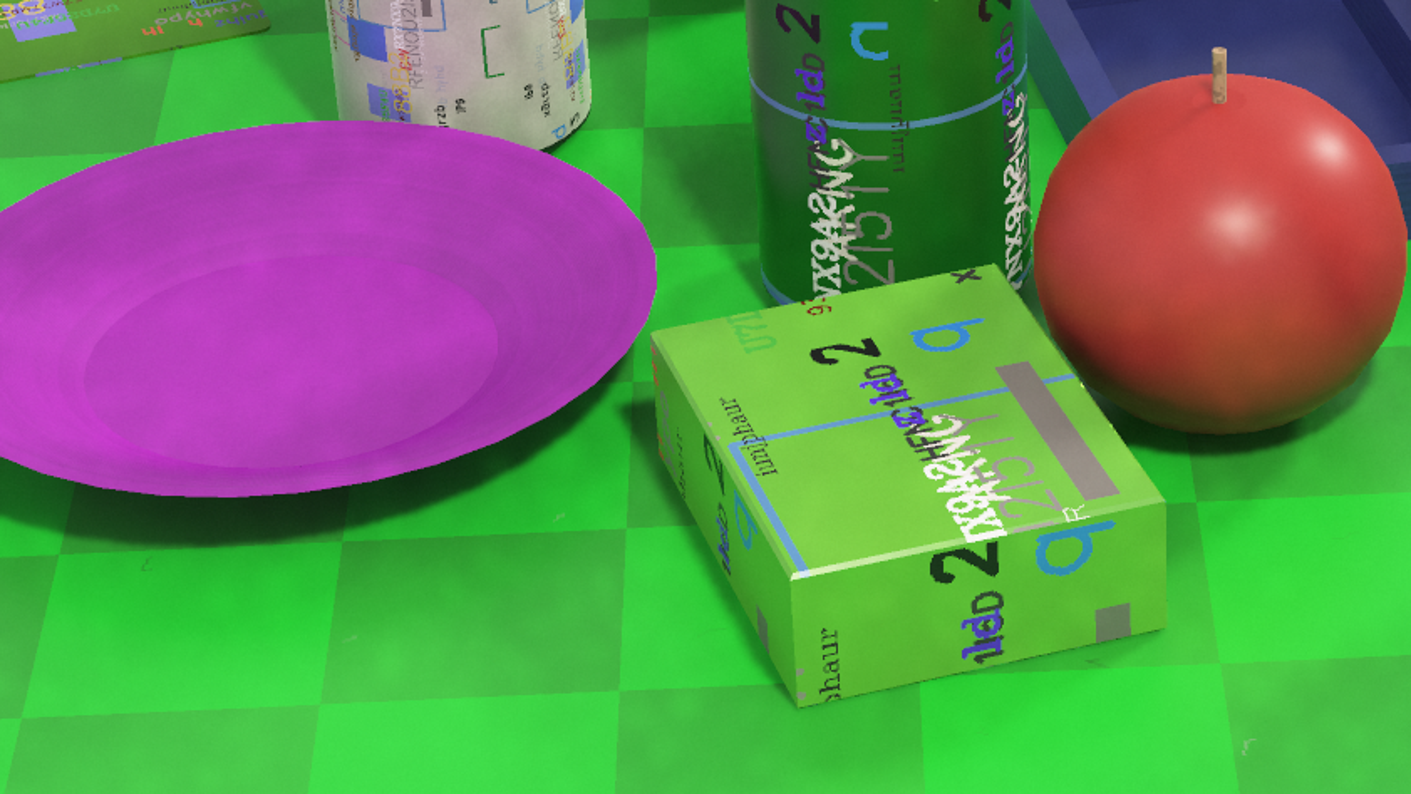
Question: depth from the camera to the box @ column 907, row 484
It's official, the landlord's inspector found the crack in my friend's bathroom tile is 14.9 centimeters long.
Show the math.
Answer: Real span: about 7.8 cm
Edges: (699, 525), (1116, 435)
Span in the image = sqrt((1116 - 699)^2 + (525 - 435)^2) = 427 px
Focal length: about 4670 px
Distance from the camera = focal length * real span / span in the image = 4670 * 7.8 / 427 = 85.3 cm
